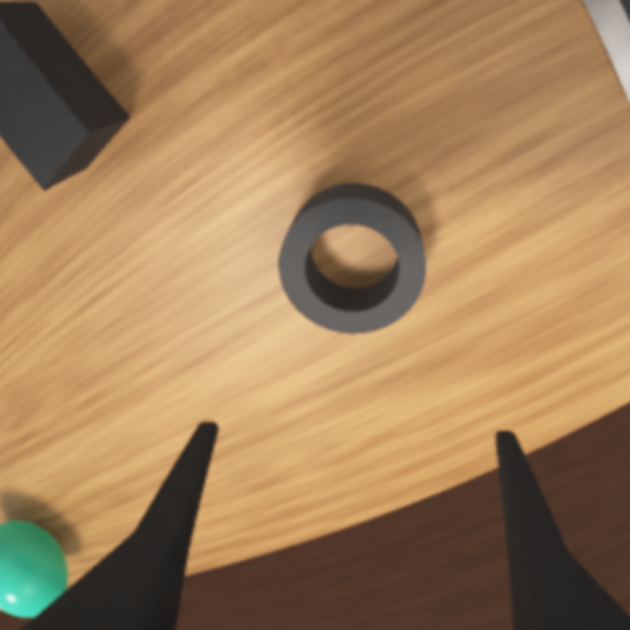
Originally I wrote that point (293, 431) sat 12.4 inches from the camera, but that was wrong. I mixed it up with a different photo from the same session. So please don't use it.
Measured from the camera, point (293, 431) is 9.3 inches away.
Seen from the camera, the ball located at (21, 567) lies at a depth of 10.5 inches.
